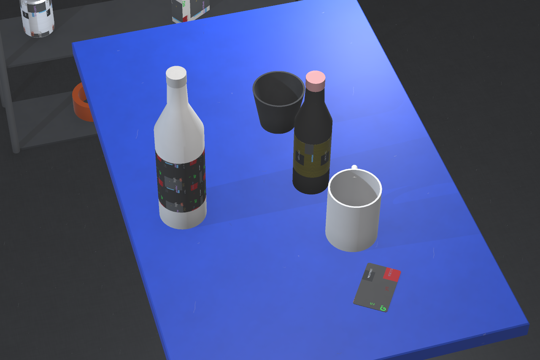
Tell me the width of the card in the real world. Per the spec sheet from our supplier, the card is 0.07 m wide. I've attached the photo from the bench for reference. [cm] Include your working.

True size ≈ 7.0 cm, as given
No estimate is needed, so the answer is 7.0 cm.
